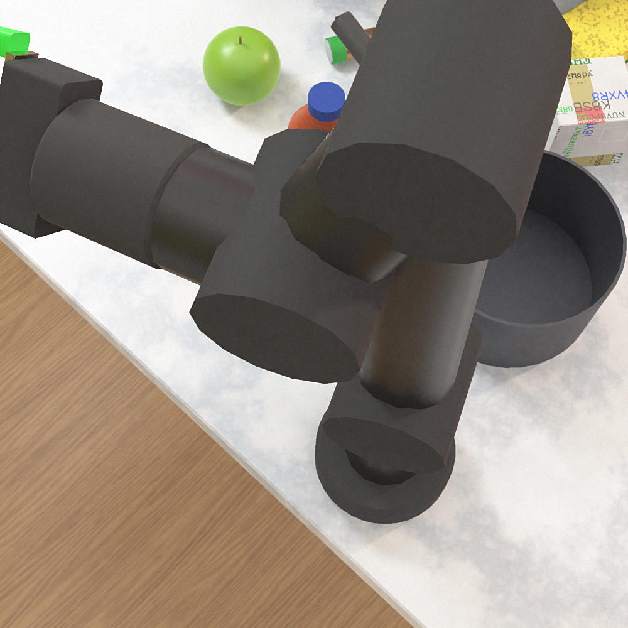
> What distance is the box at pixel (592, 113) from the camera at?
about 0.983 meters
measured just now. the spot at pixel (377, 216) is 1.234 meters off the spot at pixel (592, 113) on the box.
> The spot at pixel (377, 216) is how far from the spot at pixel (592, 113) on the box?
1.234 meters
